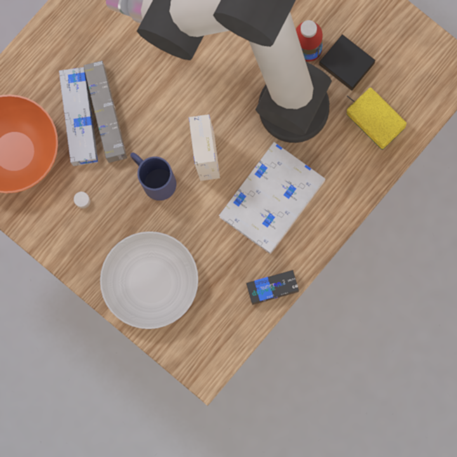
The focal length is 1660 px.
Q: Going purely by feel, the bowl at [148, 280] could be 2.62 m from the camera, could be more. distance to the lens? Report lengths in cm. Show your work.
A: Real span ≈ 18.5 cm
Endpoints: (100, 280), (197, 280)
Span in pixels = 197 − 100 = 97 px
Depth = focal length × real span ÷ span in pixels = 1660 × 18.5 ÷ 97 = 316.6 cm
